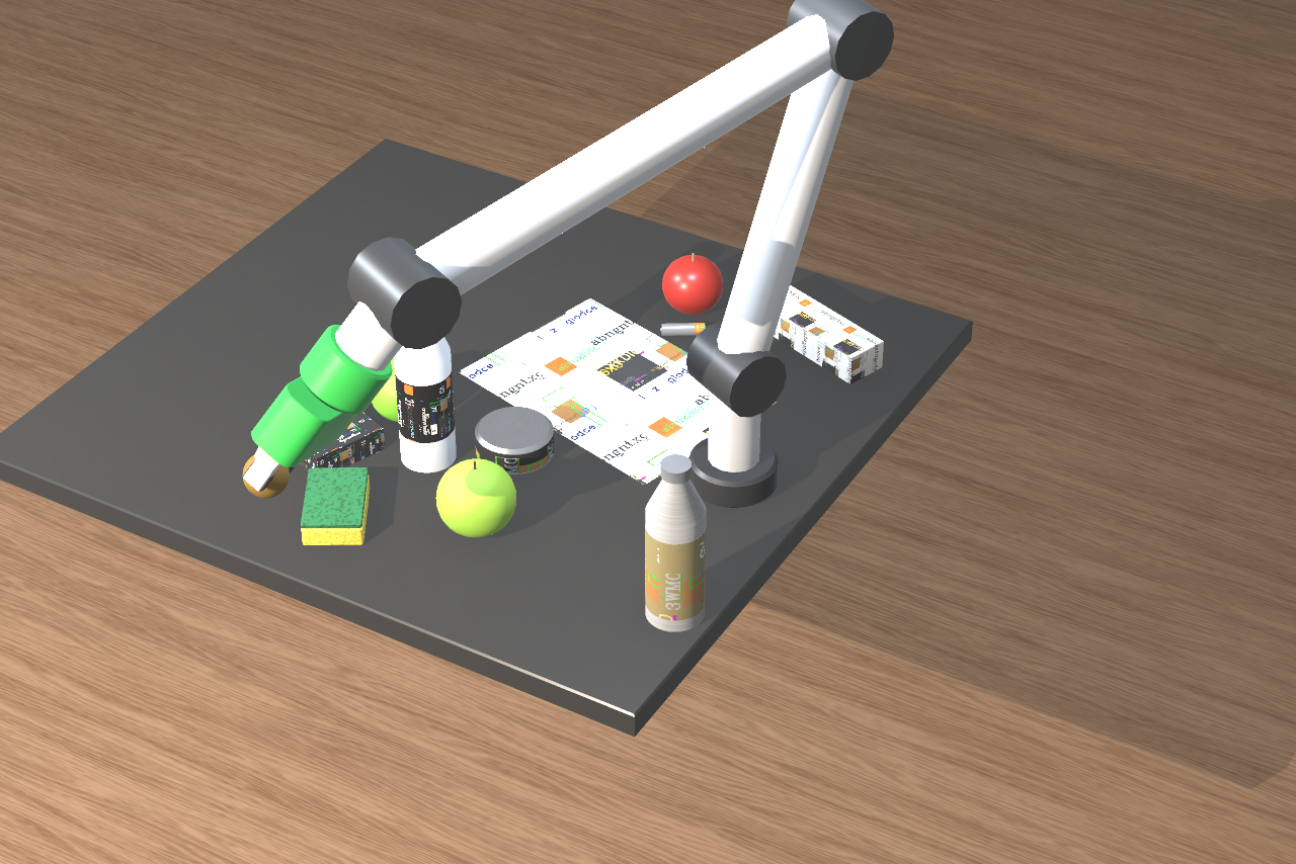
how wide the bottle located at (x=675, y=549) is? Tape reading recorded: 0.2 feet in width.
0.2 feet
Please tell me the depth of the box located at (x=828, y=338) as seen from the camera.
10.1 feet
